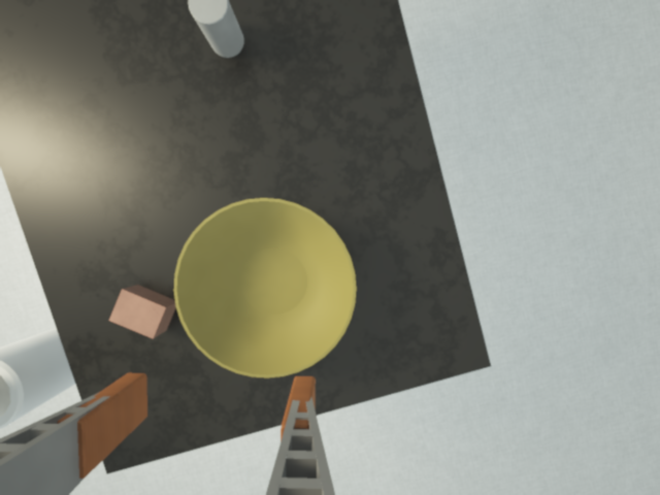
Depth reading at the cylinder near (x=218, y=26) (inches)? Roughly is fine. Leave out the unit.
11
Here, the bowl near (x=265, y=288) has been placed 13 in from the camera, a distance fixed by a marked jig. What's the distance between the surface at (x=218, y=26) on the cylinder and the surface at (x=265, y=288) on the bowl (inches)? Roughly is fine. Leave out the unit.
11
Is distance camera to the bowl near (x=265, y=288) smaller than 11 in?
No.
